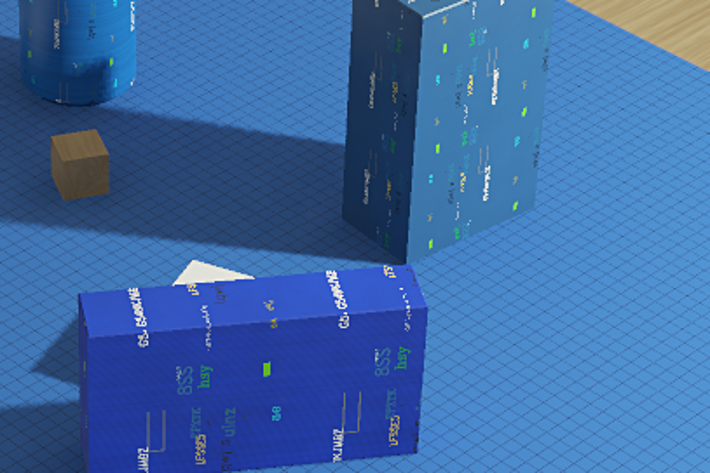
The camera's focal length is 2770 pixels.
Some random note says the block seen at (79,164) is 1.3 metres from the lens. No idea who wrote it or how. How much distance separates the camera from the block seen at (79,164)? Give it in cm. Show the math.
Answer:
Real size ≈ 3.3 cm
Edge pixels: (52, 169), (107, 160)
Apparent size = √((107 − 52)² + (169 − 160)²) = 56 px
Distance = focal length × real size ÷ apparent size = 2770 × 3.3 ÷ 56 = 163.2 cm
